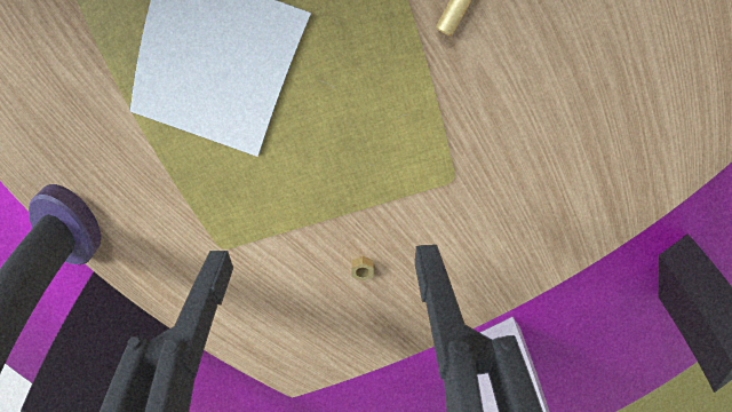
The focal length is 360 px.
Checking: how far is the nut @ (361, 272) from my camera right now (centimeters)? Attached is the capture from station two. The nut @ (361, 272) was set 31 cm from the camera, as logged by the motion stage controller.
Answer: According to the information above, 31 cm.
